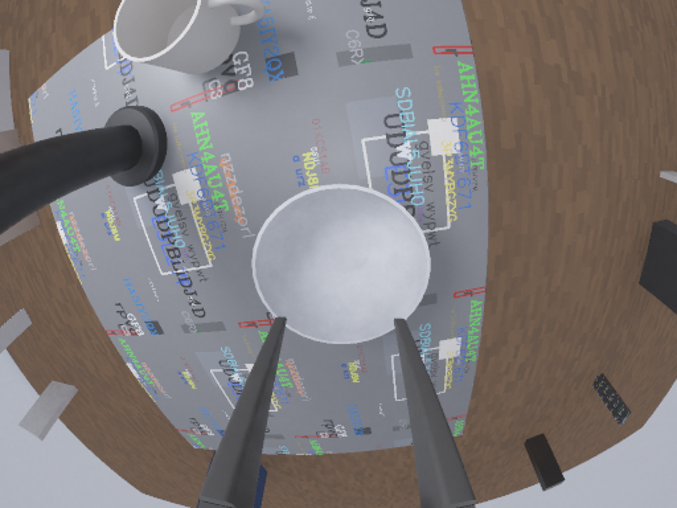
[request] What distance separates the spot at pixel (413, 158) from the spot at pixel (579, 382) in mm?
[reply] 2597
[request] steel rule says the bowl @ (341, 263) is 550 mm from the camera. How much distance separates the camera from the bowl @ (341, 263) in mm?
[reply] 550
